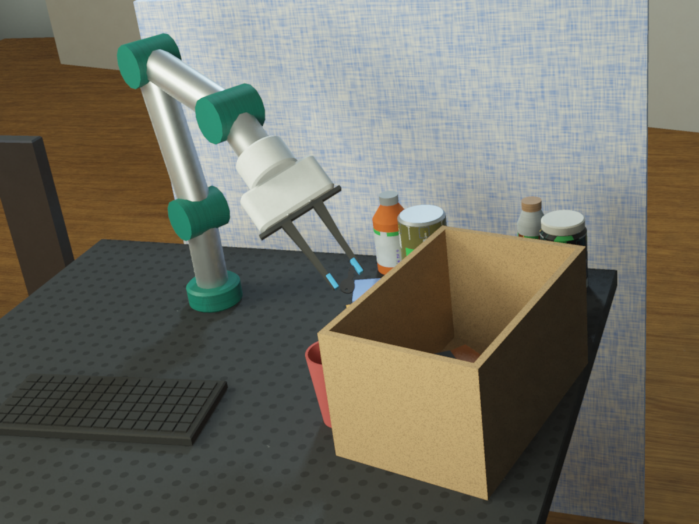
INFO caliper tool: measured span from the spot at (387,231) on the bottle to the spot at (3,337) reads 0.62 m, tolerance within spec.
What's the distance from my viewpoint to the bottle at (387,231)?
1.61 m.
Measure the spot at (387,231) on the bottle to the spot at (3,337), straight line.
0.62 m.
